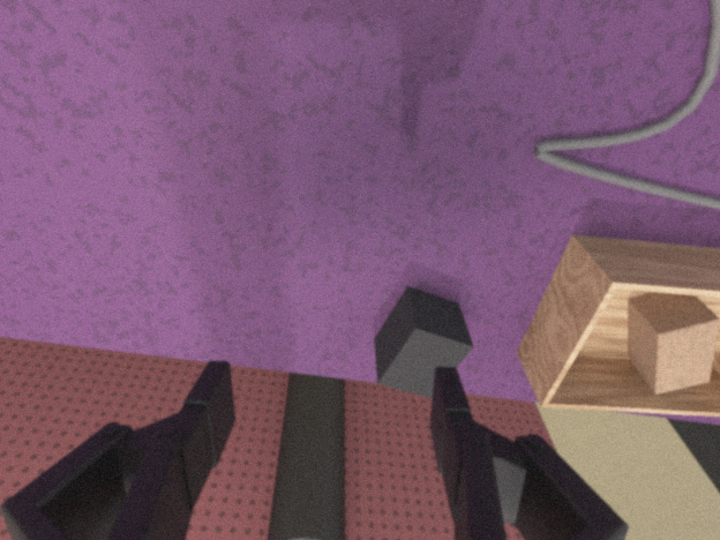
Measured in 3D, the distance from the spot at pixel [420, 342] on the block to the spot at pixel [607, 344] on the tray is 15.6 centimeters.
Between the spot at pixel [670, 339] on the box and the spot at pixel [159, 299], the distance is 31.9 centimeters.
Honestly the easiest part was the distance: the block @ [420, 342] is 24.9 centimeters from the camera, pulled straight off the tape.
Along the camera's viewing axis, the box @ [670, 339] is 25.7 centimeters out.
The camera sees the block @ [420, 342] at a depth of 24.9 centimeters.
